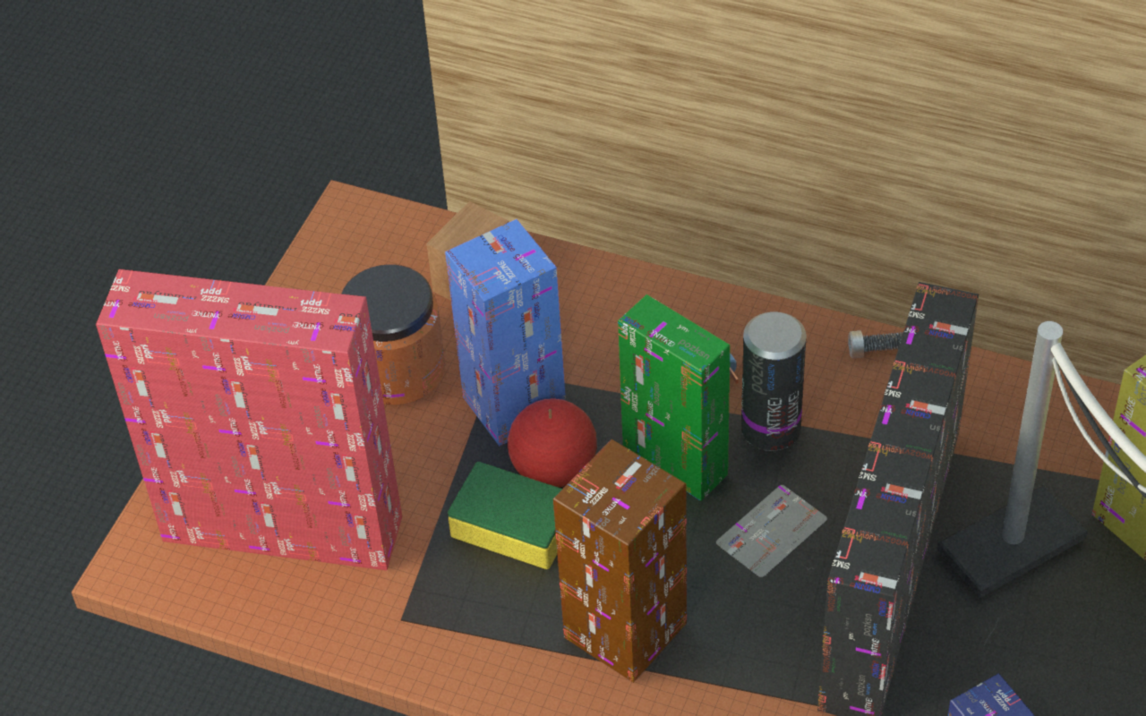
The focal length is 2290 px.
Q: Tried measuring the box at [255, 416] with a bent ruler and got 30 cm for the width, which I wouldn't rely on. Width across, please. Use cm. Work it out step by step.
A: Depth ≈ 186.1 cm
Edge pixels: (121, 405), (389, 435)
Span in pixels = √((389 − 121)² + (435 − 405)²) = 270 px
Physical span = depth × span in pixels / focal length = 186.1 × 270 / 2290 = 21.9 cm
